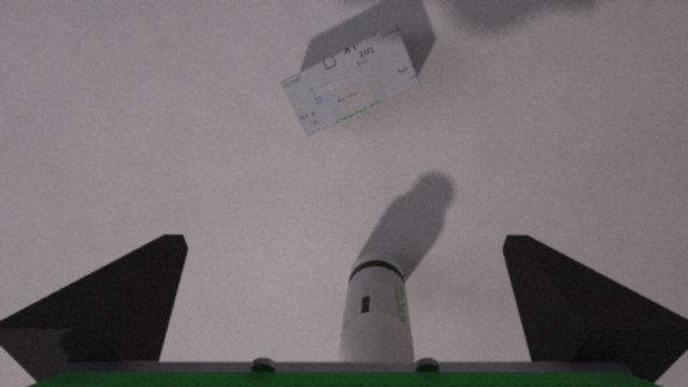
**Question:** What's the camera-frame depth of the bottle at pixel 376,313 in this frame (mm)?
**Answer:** 237 mm

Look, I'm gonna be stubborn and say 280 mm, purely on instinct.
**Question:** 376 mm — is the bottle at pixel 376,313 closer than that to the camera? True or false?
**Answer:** True

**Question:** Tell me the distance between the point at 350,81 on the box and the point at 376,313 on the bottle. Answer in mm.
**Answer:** 144 mm

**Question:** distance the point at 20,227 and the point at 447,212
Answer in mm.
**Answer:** 374 mm

